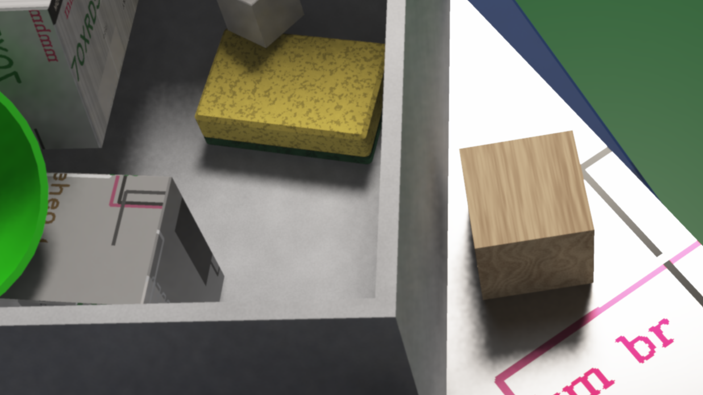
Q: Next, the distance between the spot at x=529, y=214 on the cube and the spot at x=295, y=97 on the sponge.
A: about 13.8 centimetres
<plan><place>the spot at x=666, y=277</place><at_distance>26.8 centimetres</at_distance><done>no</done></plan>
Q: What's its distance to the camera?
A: about 57.8 centimetres
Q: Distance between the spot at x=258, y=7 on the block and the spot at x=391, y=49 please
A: about 18.1 centimetres
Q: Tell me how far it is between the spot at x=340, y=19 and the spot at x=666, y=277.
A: about 21.6 centimetres
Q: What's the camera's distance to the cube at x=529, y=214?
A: about 54.7 centimetres
